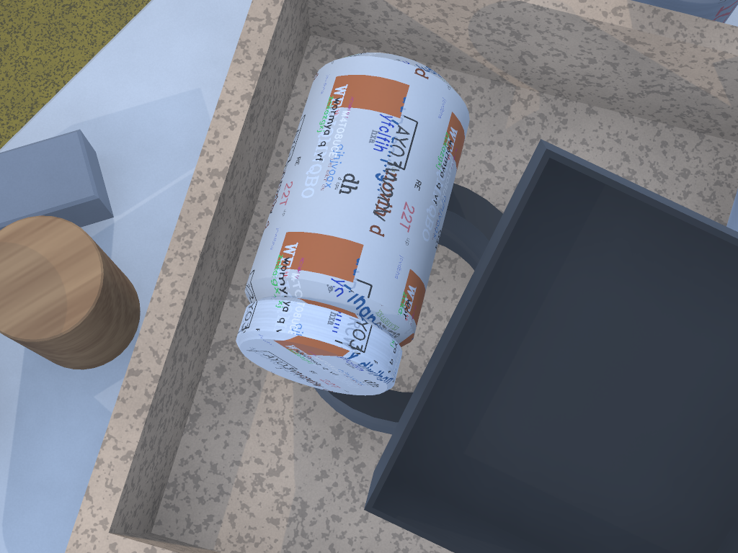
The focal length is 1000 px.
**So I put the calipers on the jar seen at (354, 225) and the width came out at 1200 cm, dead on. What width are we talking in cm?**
I think there's been a mix-up: it looks like 5.9 cm, not 1200 cm.

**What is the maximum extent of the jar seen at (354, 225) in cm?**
12.1 cm

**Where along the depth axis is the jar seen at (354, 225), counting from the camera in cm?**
32.6 cm

